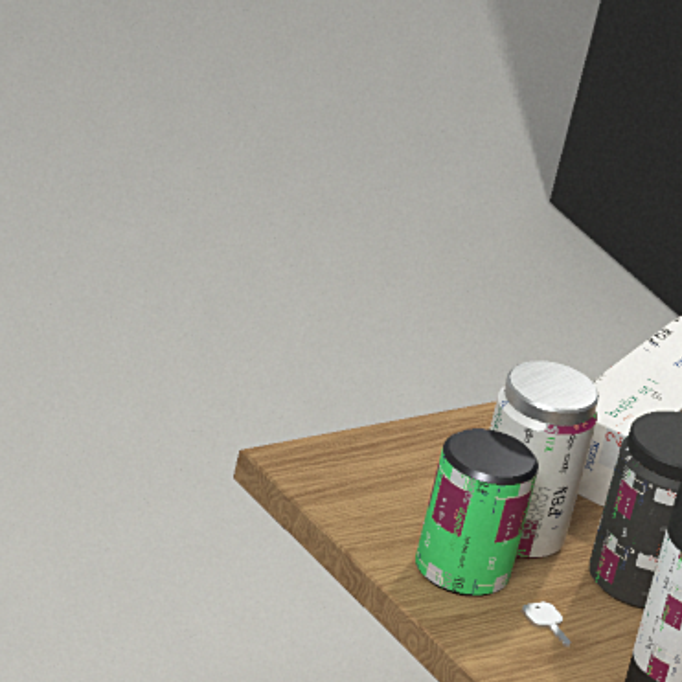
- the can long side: 13 cm
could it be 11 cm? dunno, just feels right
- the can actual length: 13 cm
